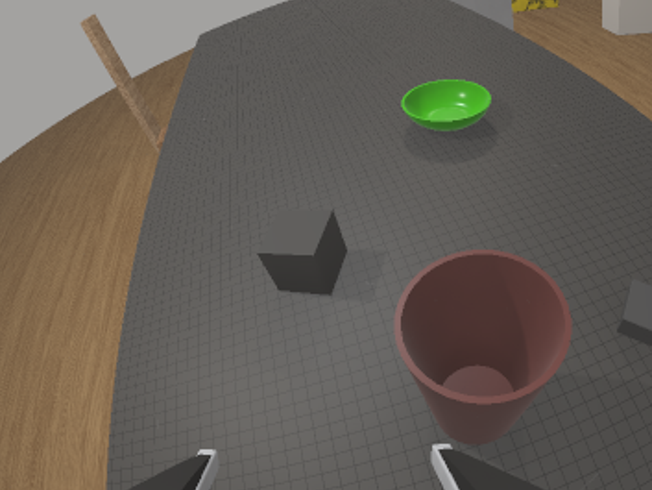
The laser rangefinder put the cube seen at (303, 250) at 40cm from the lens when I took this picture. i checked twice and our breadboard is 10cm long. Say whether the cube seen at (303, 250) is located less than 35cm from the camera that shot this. no
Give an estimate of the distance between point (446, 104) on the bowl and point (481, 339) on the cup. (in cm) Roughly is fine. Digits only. 44
